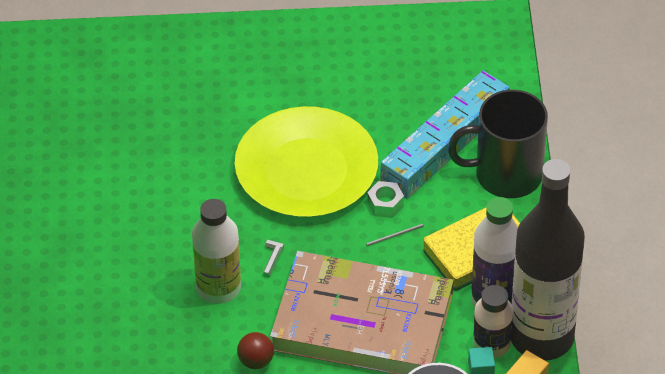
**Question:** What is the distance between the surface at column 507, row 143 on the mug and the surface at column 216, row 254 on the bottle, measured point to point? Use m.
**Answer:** 0.38 metres

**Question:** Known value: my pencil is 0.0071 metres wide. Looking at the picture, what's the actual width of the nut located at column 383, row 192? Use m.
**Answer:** 0.04 metres

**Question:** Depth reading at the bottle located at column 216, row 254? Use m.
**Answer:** 3.09 metres

